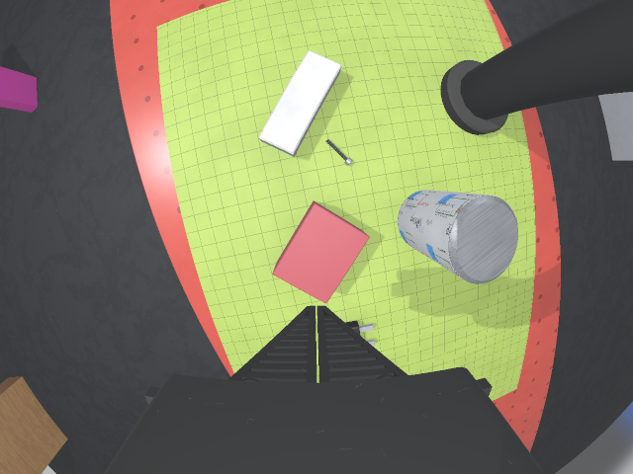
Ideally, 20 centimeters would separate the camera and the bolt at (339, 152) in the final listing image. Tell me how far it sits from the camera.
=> 27 centimeters
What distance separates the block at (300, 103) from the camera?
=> 23.9 centimeters
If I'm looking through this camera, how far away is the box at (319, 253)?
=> 25.1 centimeters
